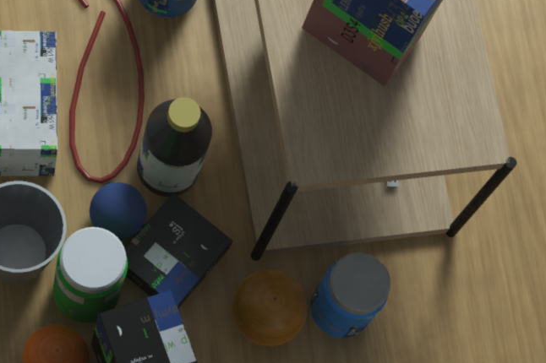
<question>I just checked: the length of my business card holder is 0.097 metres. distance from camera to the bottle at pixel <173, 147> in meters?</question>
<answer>1.6 metres</answer>
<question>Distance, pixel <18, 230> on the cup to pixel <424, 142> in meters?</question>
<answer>0.4 metres</answer>
